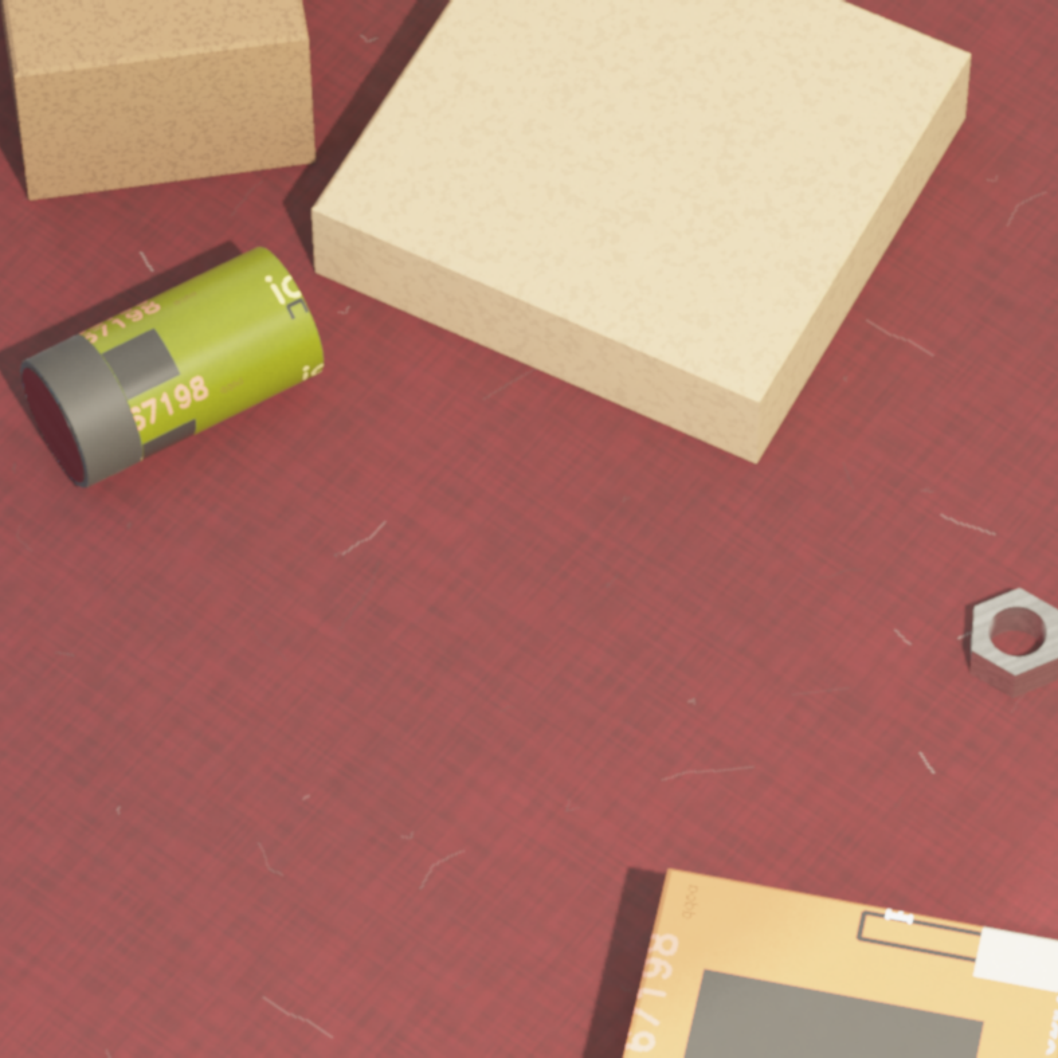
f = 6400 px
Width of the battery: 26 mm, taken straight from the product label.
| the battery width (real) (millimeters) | 26 |
